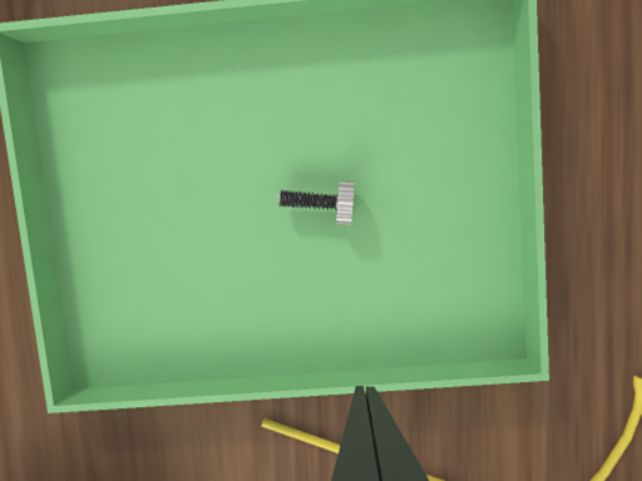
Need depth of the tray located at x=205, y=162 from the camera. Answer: 238 mm
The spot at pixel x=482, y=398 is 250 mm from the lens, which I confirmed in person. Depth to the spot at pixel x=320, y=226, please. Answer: 239 mm
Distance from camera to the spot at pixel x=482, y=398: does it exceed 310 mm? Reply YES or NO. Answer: NO
